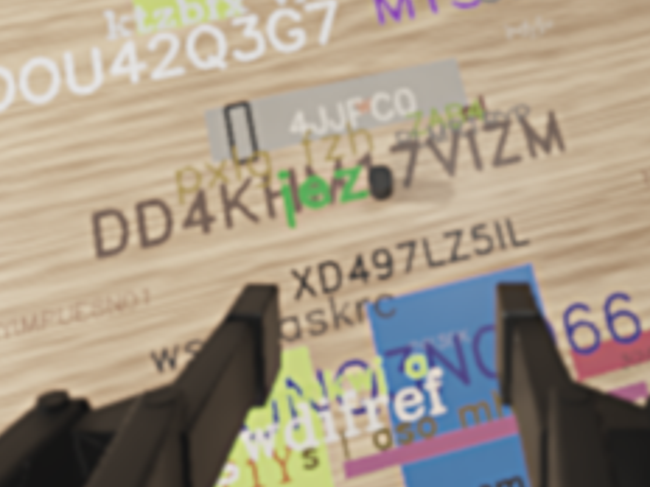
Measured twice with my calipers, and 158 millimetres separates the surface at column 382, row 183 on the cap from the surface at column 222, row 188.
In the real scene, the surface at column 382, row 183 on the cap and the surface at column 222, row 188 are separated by 158 millimetres, point to point.
